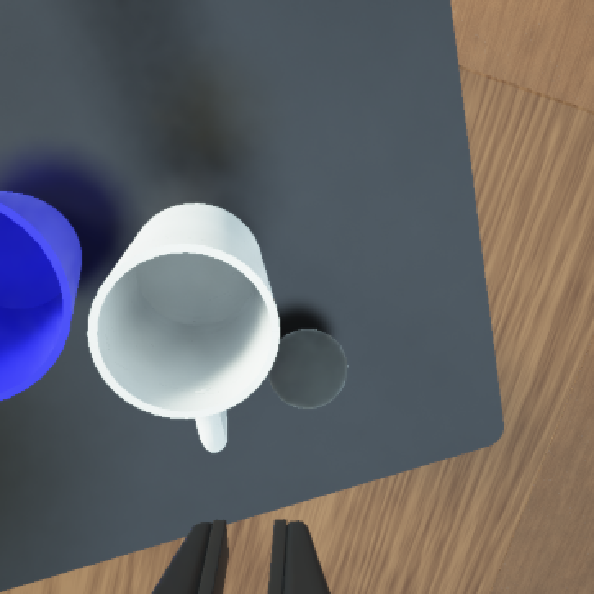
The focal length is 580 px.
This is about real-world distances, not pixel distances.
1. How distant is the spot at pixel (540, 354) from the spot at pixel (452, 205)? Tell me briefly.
Close to 115 mm.
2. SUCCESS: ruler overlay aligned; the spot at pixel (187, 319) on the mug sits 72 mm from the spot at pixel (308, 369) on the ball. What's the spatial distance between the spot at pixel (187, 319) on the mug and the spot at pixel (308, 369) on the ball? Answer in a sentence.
No need to estimate: it's 72 mm.
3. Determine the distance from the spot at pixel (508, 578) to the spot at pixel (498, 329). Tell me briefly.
Straight line: 1403 mm.
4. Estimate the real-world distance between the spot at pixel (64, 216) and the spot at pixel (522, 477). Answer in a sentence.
It comes to 320 mm.
